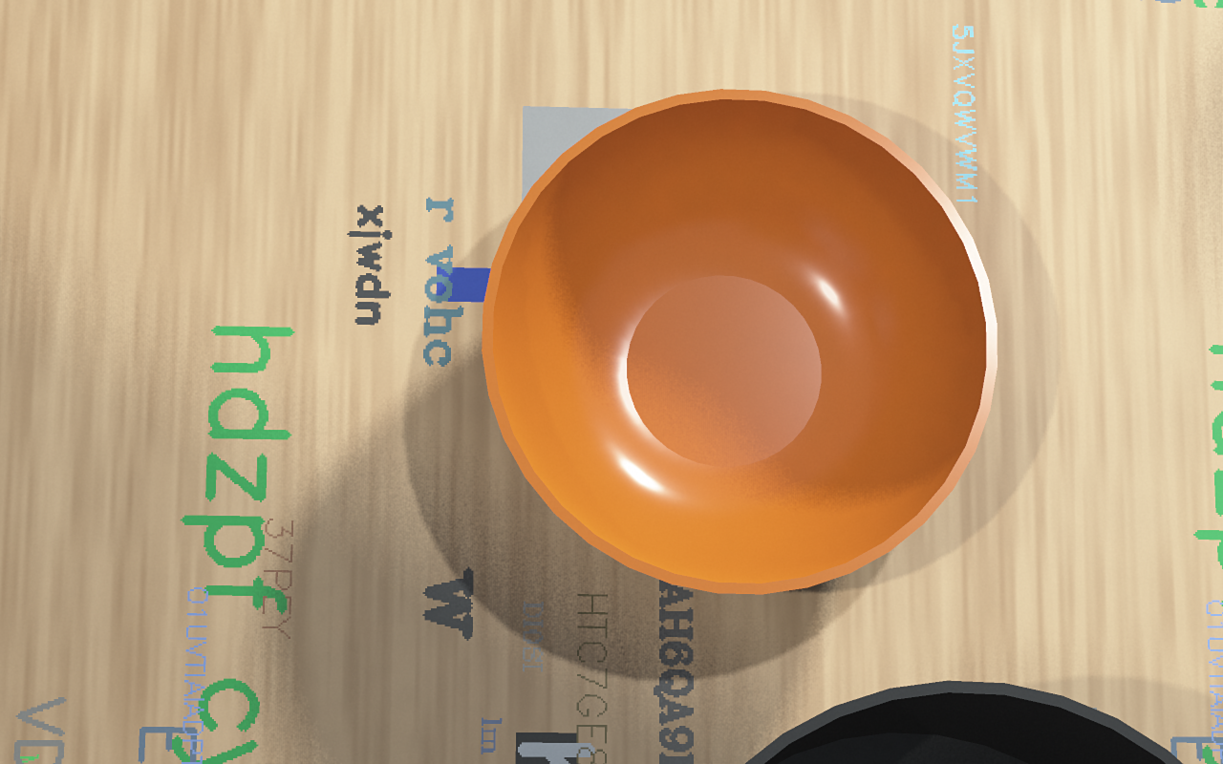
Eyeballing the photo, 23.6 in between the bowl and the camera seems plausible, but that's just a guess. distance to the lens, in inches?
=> 31.4 in.
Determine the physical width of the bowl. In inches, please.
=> 5.6 in.
